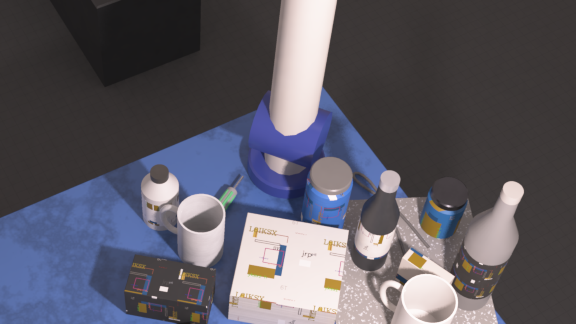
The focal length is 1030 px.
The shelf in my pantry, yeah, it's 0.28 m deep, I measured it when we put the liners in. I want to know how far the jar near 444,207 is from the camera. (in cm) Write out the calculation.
Physical size ≈ 6.5 cm
Endpoints: (426, 200), (462, 215)
Apparent size = √((462 - 426)² + (215 - 200)²) = 39 px
Distance from the camera = focal length · physical size / apparent size = 1030 · 6.5 / 39 = 171.7 cm
